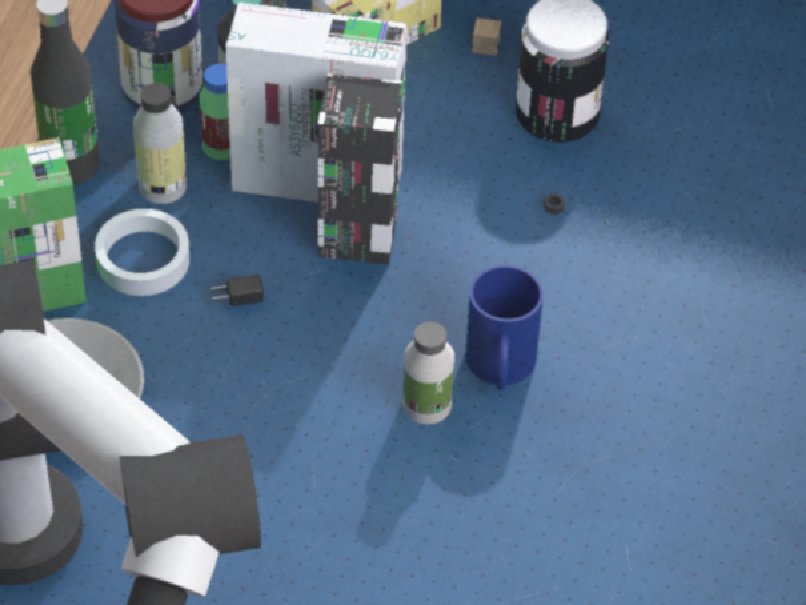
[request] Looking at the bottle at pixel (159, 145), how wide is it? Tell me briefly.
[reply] In reality, the bottle at pixel (159, 145) is 0.05 m wide.
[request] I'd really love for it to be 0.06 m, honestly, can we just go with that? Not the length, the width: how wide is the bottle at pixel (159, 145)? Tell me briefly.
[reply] The bottle at pixel (159, 145) measures 0.05 m across.
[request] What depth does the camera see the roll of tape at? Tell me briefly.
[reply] The range from the camera to the roll of tape is 2.64 m.
